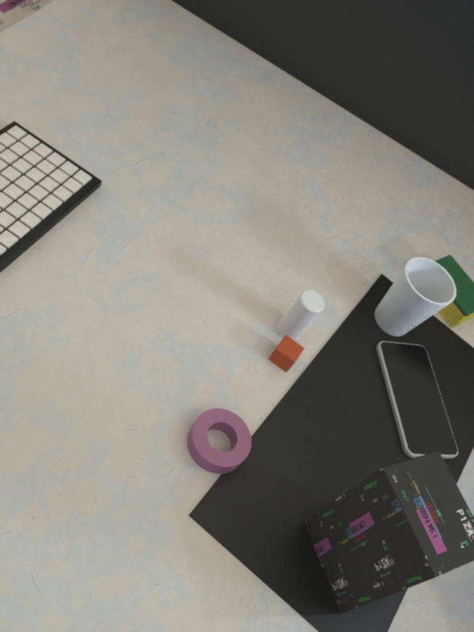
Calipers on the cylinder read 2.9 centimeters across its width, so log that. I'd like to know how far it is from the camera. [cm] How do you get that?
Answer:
True span = 2.9 cm (as stated)
Edges: (290, 307), (310, 323)
Span in the image = √((310 - 290)² + (323 - 307)²) = 26 px
Focal length ≈ 650 px
Distance from the camera = focal length × true span / span in the image = 650 × 2.9 / 26 = 72.5 cm
